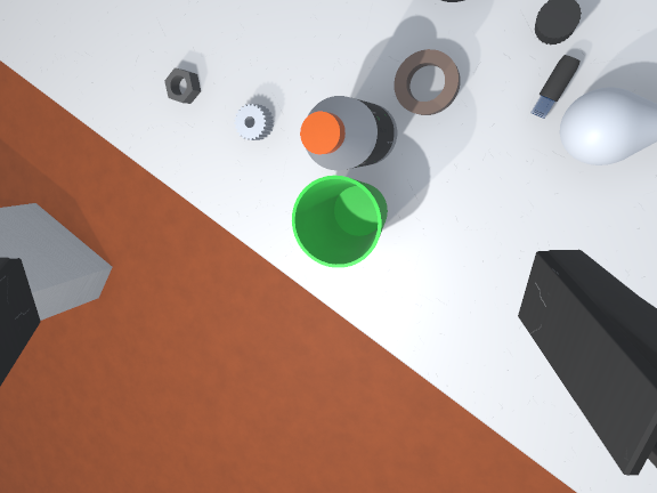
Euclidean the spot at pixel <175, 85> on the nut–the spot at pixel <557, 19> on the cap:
36 cm
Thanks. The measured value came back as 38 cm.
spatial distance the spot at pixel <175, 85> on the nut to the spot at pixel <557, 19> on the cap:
38 cm
